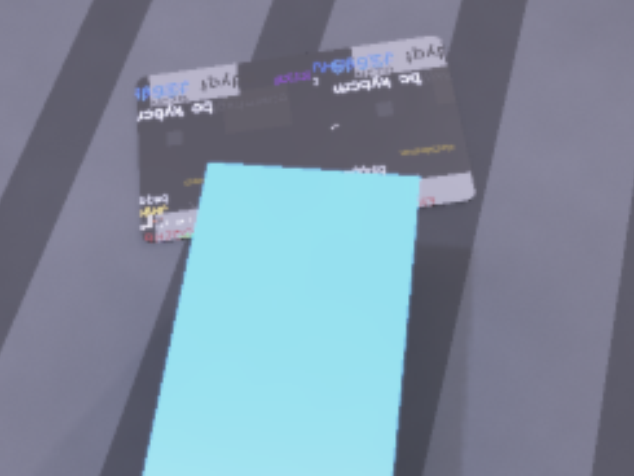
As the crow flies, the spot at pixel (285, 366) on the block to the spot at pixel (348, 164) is 80 mm.
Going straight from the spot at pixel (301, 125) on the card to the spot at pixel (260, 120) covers 11 mm.
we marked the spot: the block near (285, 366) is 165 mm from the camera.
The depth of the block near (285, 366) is 165 mm.
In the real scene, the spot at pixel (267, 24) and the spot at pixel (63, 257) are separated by 90 mm, point to point.
